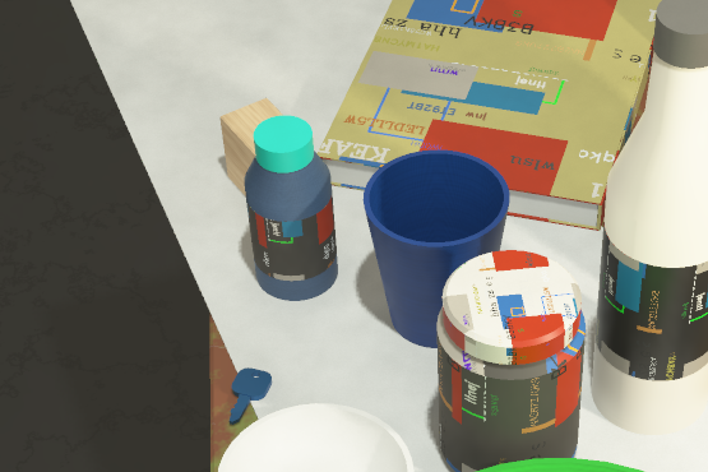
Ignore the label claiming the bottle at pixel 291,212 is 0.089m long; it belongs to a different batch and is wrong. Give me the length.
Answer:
0.102m.
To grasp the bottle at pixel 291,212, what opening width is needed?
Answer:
0.044m.
